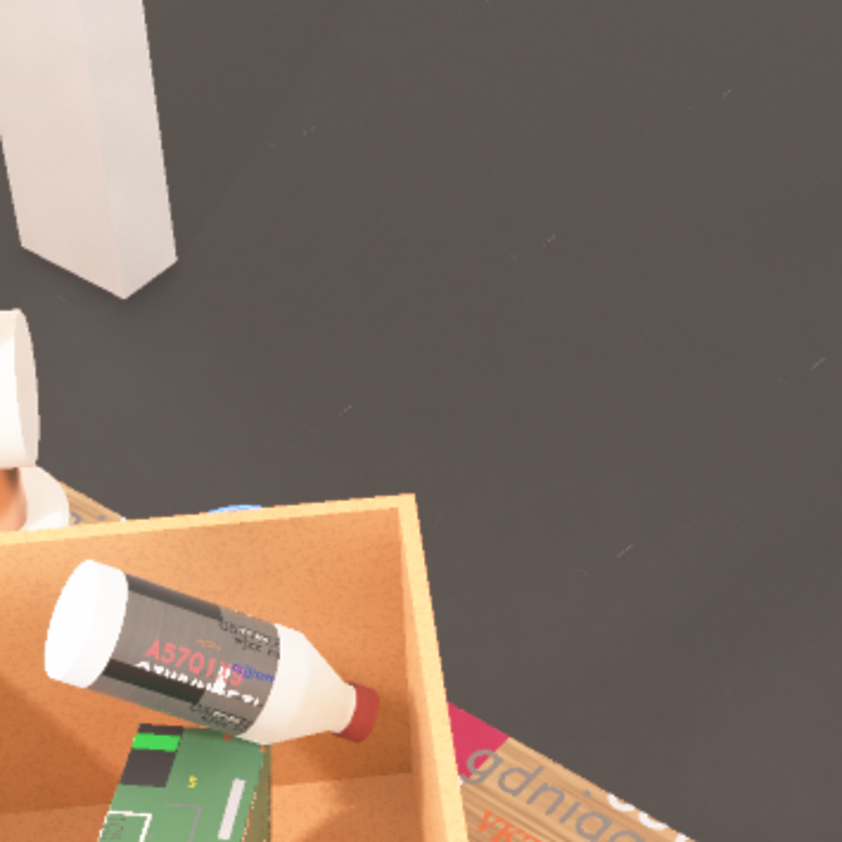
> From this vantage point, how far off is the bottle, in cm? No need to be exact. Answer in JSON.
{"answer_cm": 119}
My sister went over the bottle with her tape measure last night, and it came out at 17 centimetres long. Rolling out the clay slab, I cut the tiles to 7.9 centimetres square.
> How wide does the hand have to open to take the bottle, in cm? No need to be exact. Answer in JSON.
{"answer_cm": 6}
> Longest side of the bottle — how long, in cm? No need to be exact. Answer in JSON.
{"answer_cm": 17}
